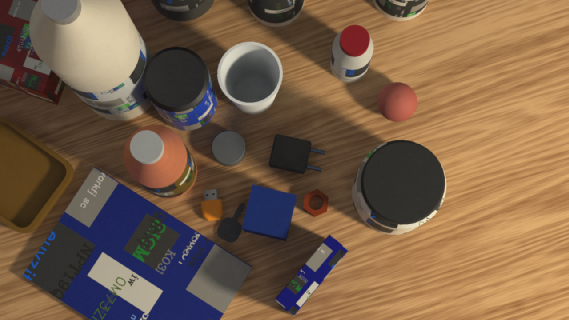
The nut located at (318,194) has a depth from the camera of 1149 mm.
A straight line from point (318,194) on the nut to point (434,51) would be 207 mm long.
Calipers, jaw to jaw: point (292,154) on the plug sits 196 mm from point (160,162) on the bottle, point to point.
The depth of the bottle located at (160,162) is 1003 mm.
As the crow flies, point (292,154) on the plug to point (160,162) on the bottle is 196 mm.
